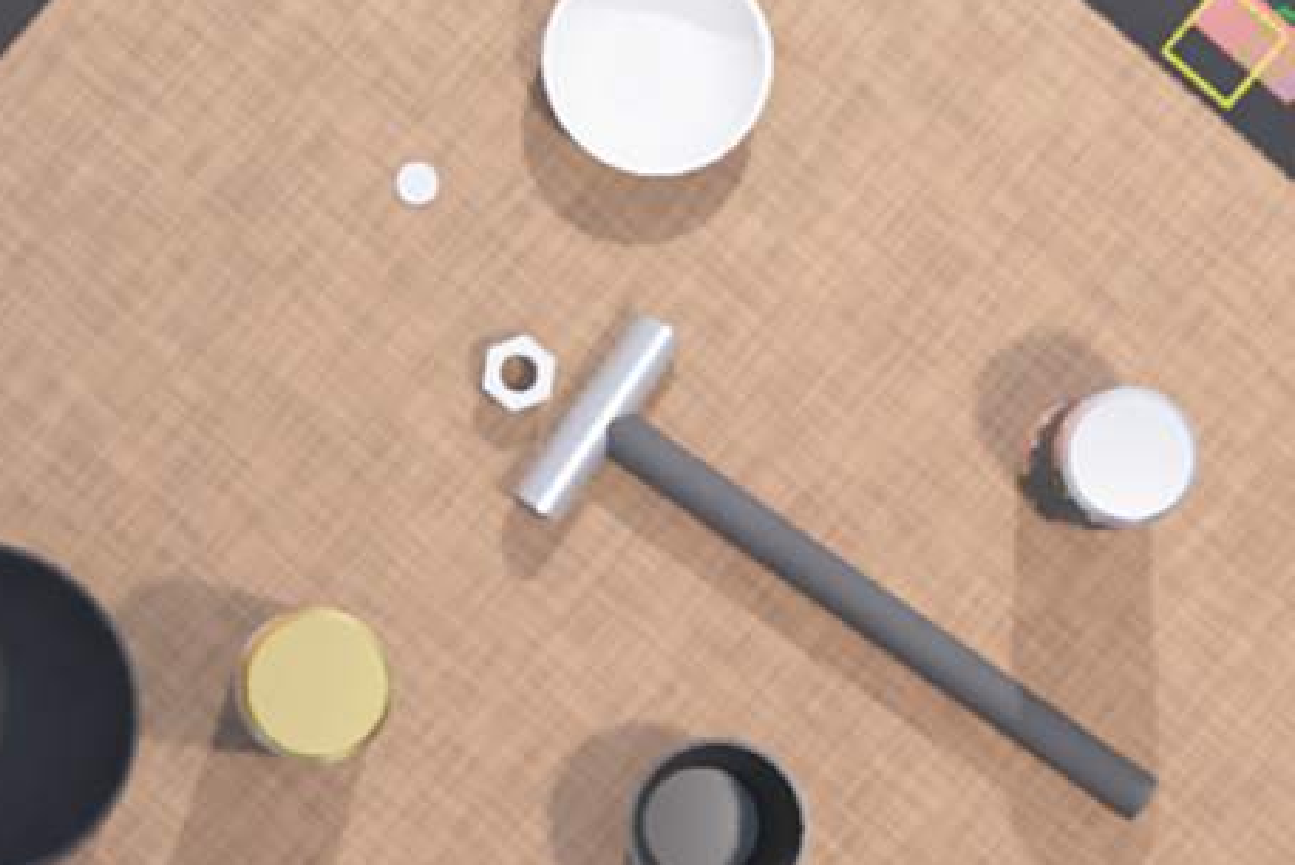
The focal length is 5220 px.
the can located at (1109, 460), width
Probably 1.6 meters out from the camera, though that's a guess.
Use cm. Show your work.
Distance ≈ 248.3 cm
Edge pixels: (1095, 396), (1121, 526)
Apparent size = √((1121 - 1095)² + (526 - 396)²) = 133 px
True size = distance × apparent size / focal length = 248.3 × 133 / 5220 = 6.3 cm
